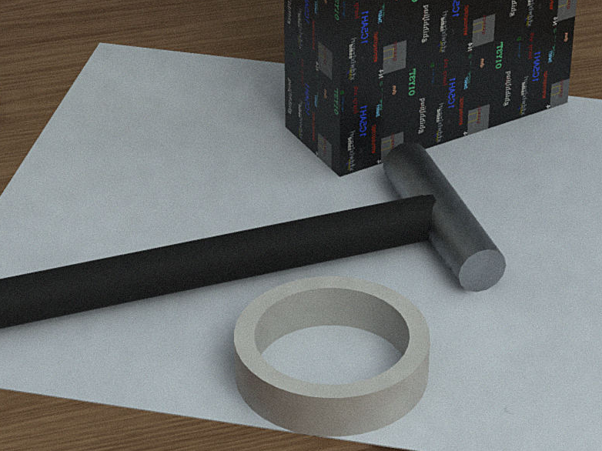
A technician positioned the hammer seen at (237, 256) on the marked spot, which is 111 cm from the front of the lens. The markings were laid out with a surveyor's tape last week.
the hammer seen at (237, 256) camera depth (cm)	111
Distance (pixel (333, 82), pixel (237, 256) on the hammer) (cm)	14
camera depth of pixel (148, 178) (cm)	122
